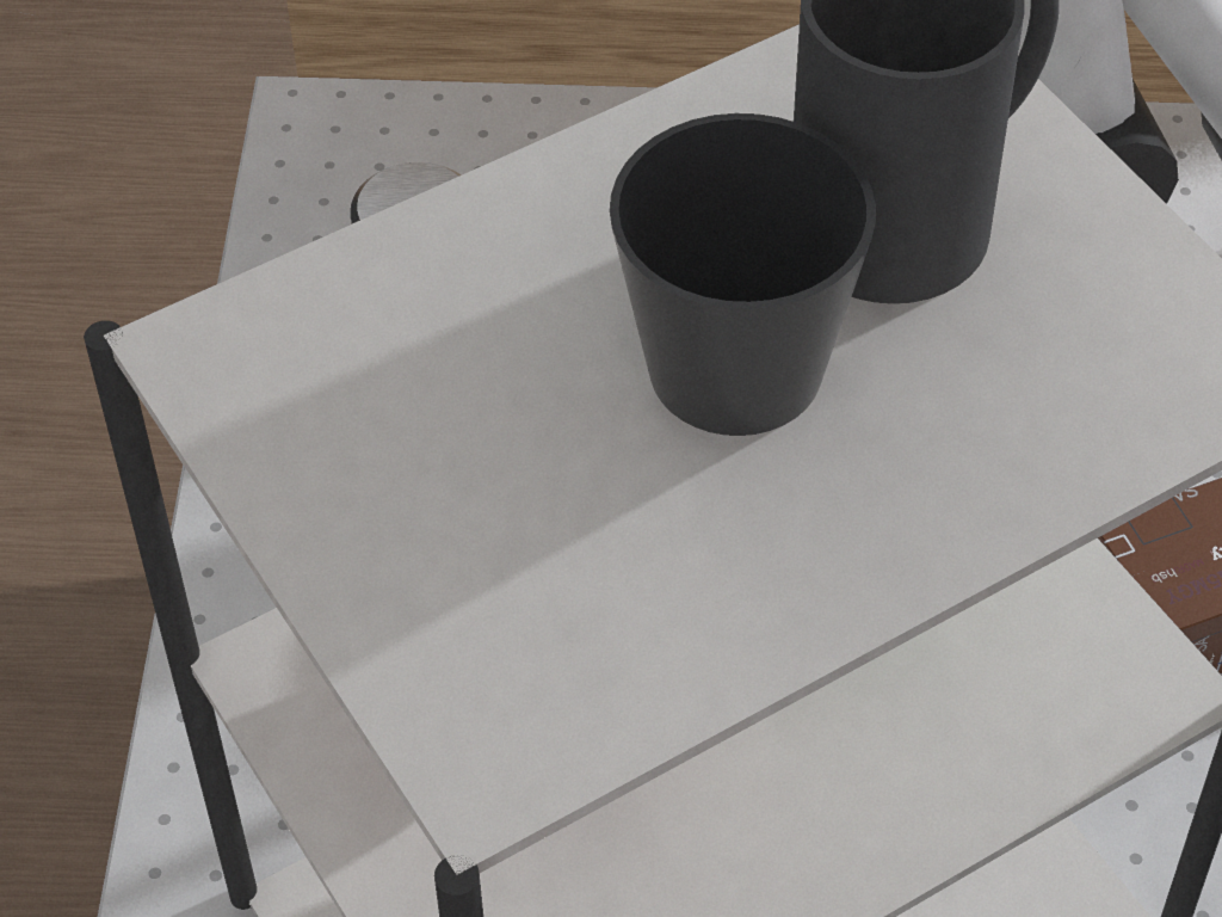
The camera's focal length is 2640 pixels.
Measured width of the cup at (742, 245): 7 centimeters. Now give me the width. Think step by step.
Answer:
True size = 7.0 cm (your figure)
There's nothing to calculate: the width is 7.0 cm.
